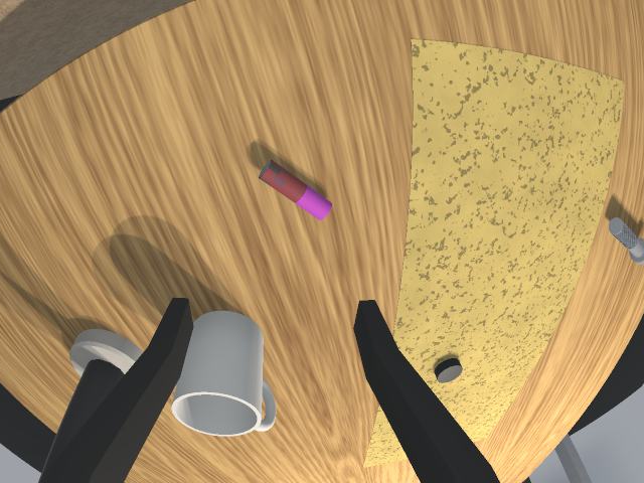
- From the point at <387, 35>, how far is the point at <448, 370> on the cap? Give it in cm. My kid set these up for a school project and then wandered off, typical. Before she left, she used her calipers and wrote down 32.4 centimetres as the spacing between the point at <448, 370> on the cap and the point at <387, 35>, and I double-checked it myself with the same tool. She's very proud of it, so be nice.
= 32.4
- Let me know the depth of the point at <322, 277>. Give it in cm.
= 25.8
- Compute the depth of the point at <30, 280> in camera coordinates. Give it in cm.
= 22.4
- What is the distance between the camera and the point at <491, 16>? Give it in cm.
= 17.2
